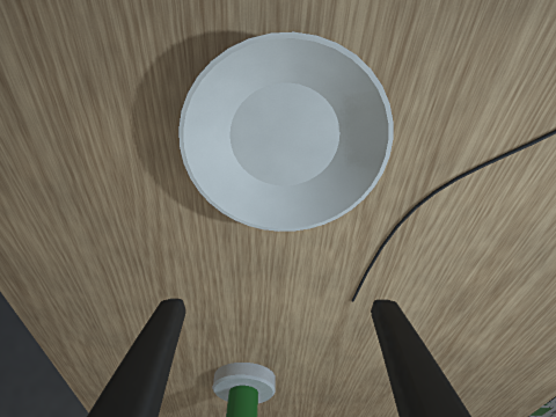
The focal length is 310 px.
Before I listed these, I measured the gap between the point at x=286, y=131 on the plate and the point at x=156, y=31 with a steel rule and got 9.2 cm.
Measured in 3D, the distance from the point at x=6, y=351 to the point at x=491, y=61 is 253.7 cm.
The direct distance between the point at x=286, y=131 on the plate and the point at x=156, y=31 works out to 9.2 cm.
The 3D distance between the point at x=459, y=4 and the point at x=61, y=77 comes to 22.6 cm.
